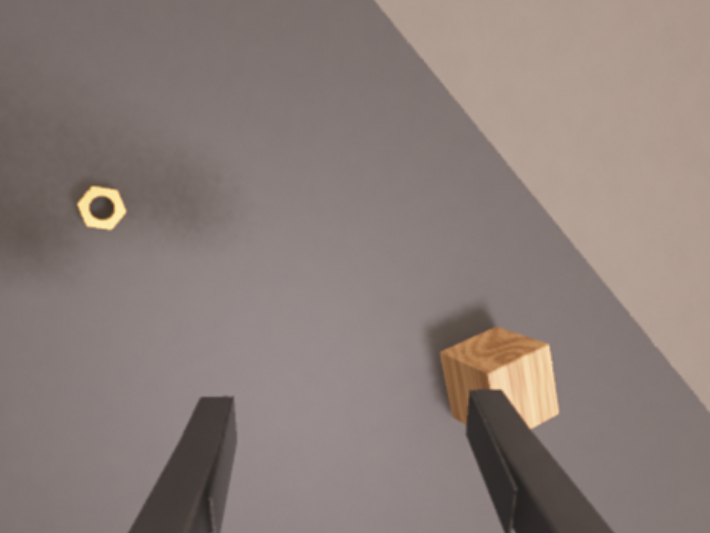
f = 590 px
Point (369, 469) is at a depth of 13 inches.
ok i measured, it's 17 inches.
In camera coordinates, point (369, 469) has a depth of 17 inches.
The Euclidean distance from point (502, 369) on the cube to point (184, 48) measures 11 inches.
